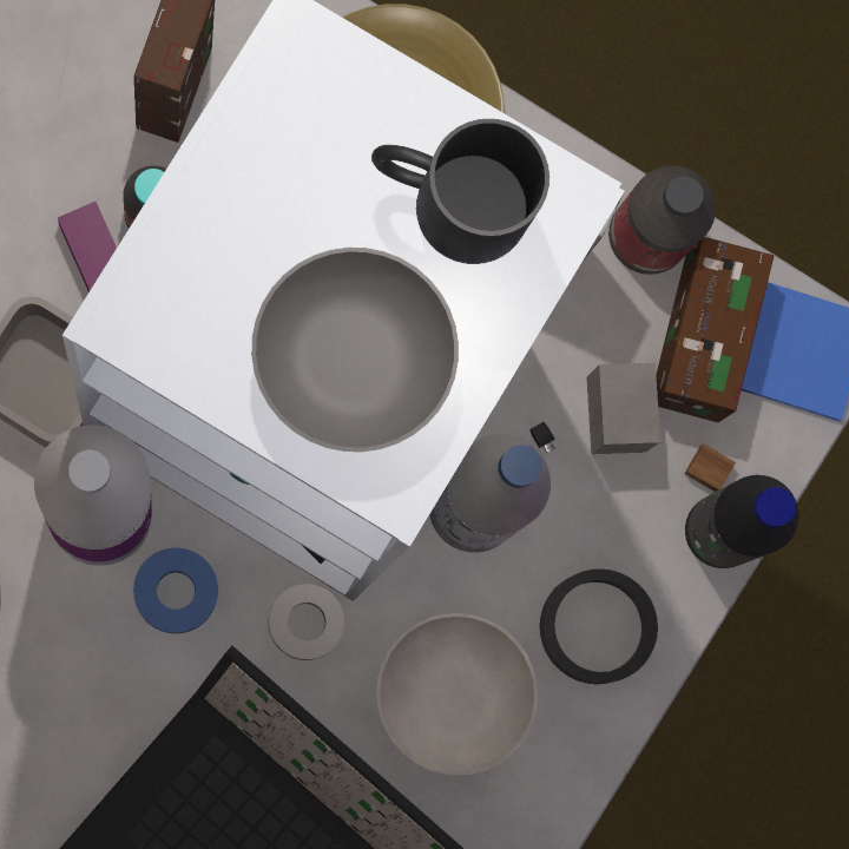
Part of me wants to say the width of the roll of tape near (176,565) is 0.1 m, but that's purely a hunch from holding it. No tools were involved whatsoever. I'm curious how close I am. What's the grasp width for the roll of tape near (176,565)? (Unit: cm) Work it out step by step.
Depth ≈ 219.9 cm
Edges: (138, 609), (213, 572)
Span in pixels = √((213 - 138)² + (609 - 572)²) = 84 px
Focal length ≈ 2640 px
True span = depth · span in pixels / focal length = 219.9 · 84 / 2640 = 7.0 cm
